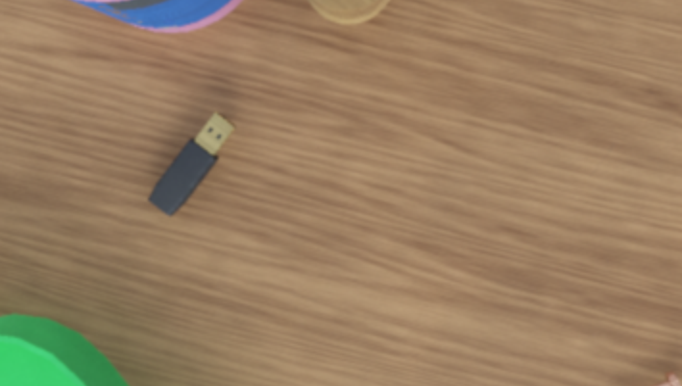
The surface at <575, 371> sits 34 cm from the camera.
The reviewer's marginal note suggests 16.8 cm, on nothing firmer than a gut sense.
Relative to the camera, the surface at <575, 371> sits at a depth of 34 cm.
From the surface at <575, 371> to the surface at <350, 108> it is 11.7 cm.
